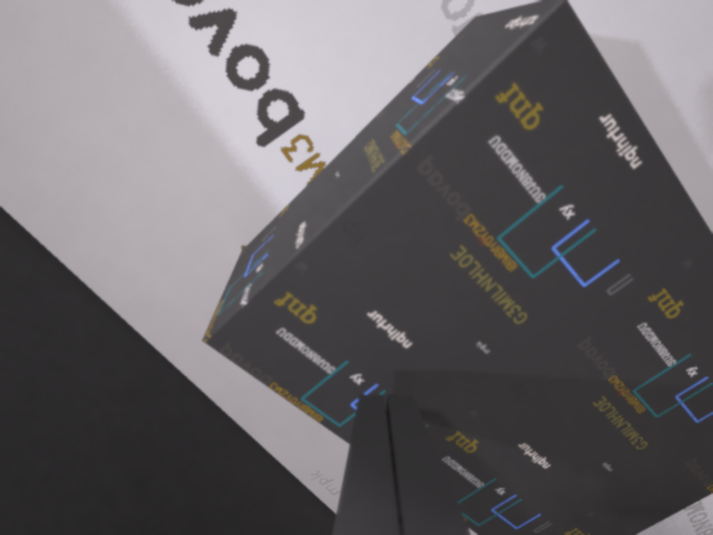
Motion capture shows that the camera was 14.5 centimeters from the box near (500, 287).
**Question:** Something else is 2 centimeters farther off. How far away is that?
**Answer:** 16.5 centimeters

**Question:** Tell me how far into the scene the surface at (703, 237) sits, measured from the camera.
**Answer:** approx. 14.1 centimeters

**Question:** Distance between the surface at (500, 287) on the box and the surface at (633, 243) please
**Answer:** approx. 4.3 centimeters

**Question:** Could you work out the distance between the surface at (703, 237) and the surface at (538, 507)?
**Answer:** approx. 13.2 centimeters

